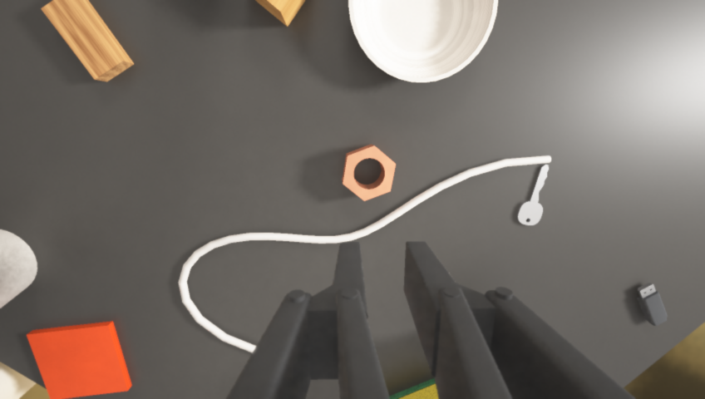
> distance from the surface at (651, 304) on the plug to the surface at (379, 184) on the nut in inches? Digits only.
11.6
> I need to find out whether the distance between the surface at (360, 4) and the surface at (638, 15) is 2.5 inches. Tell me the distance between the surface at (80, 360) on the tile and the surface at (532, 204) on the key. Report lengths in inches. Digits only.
16.8
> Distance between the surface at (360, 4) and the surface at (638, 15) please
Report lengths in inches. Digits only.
8.9
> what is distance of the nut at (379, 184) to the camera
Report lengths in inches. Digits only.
10.2
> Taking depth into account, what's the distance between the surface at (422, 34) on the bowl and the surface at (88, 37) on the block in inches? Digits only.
9.4
